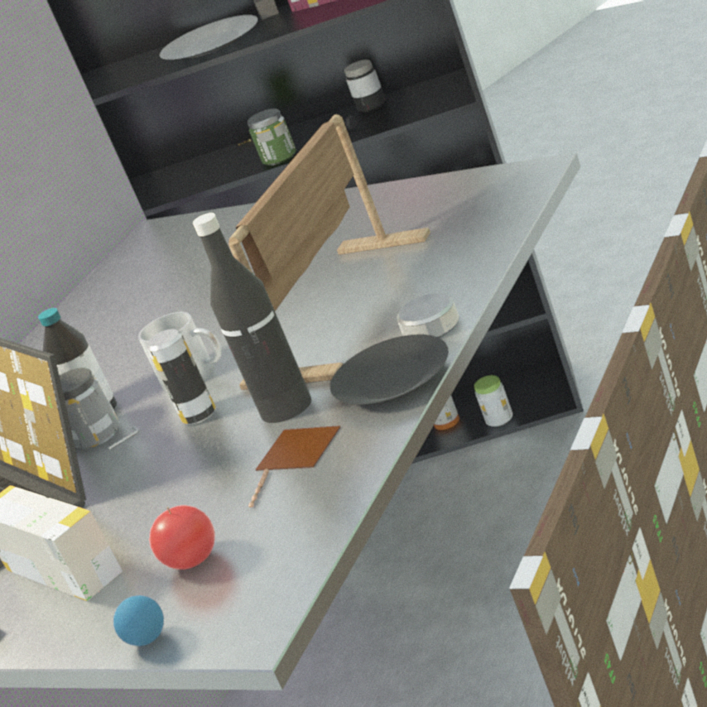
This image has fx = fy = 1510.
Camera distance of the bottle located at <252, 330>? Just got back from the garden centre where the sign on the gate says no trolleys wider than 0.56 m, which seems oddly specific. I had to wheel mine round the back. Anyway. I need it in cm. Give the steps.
Physical size ~ 30.7 cm
Endpoints: (202, 215), (290, 418)
Size in the image = sqrt((290 - 202)**2 + (418 - 215)**2) = 221 px
Depth = focal length * physical size / size in the image = 1510 * 30.7 / 221 = 209.8 cm
